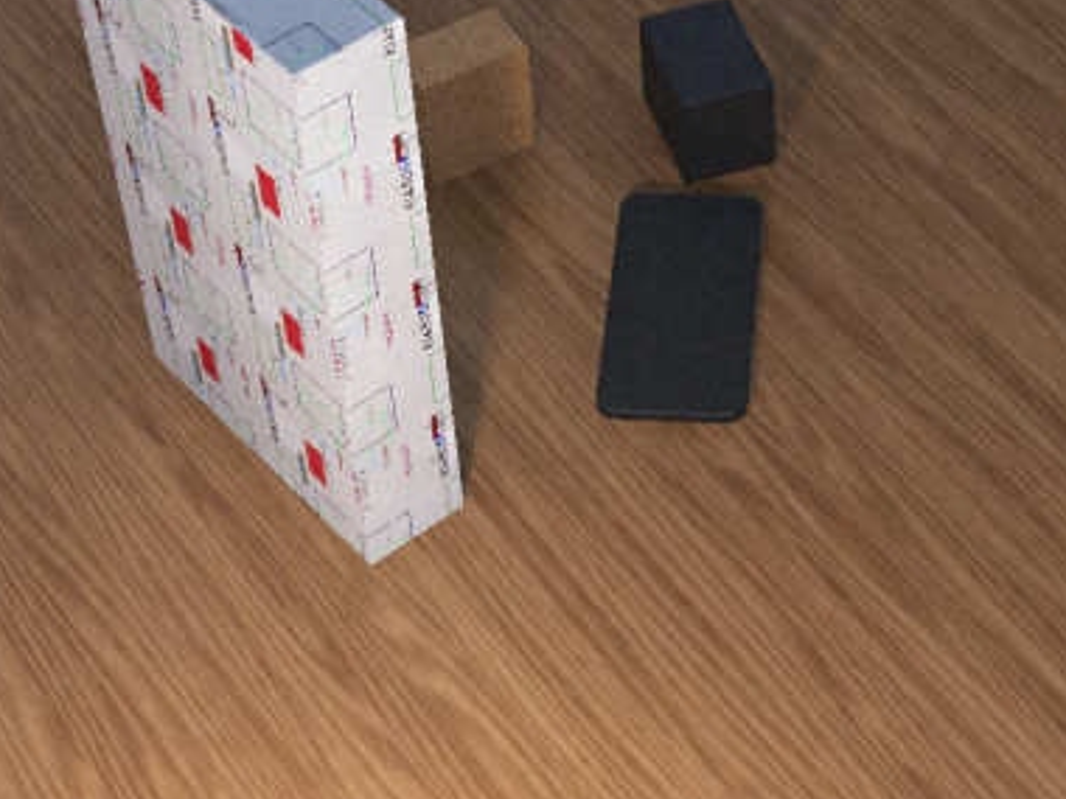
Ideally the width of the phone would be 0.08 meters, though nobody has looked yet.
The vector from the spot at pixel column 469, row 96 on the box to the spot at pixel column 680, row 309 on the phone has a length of 0.17 meters.
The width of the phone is 0.07 meters.
